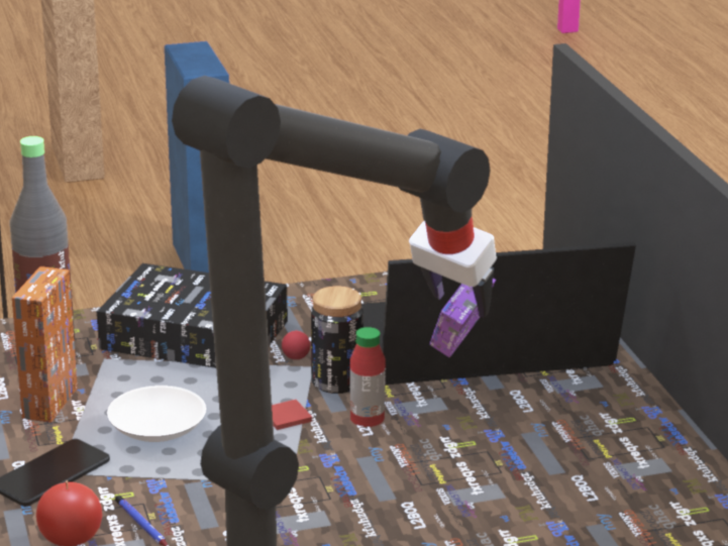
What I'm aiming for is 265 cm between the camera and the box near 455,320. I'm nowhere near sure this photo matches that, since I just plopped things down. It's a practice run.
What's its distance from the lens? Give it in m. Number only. 2.18
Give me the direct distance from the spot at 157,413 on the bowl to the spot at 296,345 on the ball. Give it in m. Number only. 0.23
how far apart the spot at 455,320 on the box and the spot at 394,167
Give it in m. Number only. 0.28
